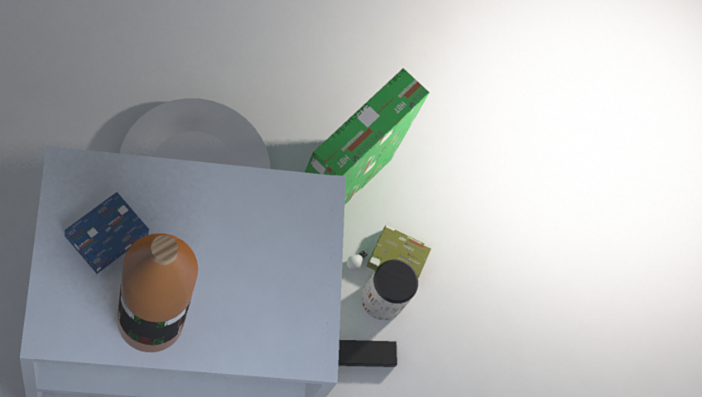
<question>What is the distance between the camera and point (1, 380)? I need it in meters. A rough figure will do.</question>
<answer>~2.1 meters</answer>
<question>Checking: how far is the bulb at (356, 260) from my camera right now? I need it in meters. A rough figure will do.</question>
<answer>~2.3 meters</answer>
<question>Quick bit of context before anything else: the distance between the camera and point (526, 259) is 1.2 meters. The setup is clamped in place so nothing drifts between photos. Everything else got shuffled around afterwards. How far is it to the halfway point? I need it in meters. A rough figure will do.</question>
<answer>0.6 meters</answer>
